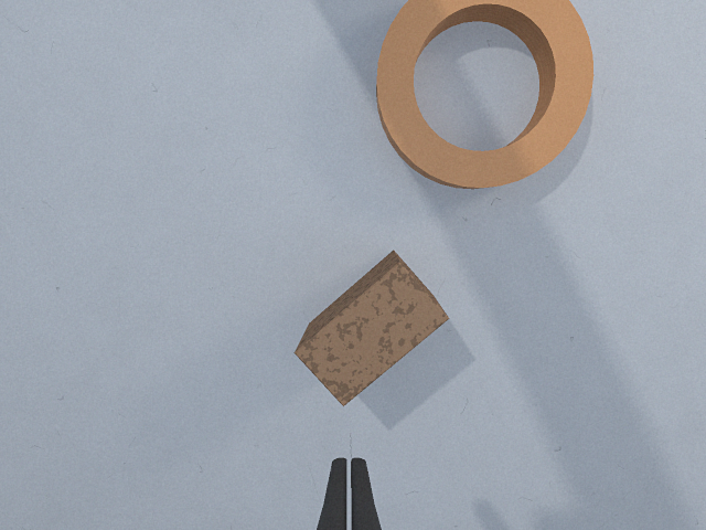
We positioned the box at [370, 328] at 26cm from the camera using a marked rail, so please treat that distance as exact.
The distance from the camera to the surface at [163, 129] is 32cm.
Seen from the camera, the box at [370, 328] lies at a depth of 26cm.
